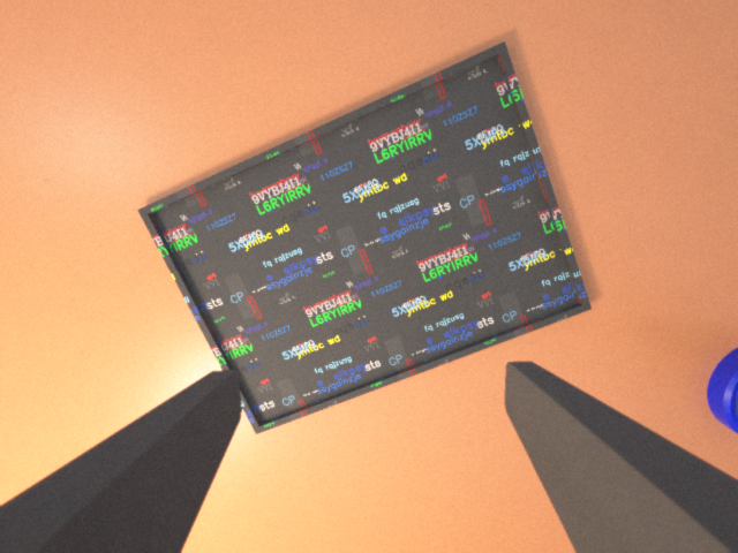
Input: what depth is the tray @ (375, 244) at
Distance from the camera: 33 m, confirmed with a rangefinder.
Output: Roughly 32.6 cm. The 33 m figure must have the wrong number or unit.
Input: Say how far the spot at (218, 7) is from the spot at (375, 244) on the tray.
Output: About 21.6 cm, straight-line.
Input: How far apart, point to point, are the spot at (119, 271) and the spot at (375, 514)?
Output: roughly 32.9 cm
